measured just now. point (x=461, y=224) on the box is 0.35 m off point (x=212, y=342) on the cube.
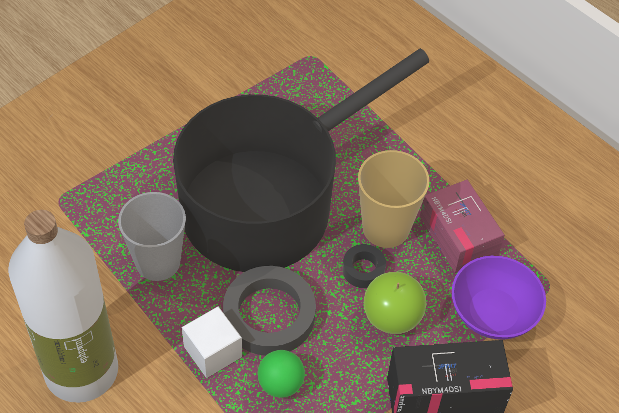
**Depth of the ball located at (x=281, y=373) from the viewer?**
Depth: 1.34 m.

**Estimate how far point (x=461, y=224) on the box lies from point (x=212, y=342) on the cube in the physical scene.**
It's 0.35 m, as stated.

